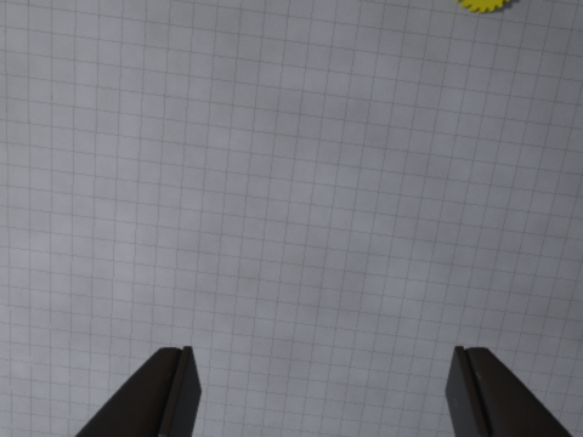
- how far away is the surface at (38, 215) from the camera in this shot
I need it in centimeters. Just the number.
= 36.4
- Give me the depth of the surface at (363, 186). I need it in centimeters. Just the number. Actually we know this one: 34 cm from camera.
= 34
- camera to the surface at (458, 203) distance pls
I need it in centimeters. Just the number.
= 33.8
